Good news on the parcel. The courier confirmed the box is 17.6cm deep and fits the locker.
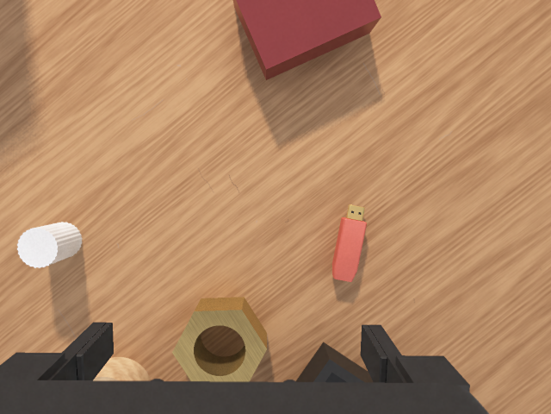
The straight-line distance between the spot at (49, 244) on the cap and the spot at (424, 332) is 18.8cm.
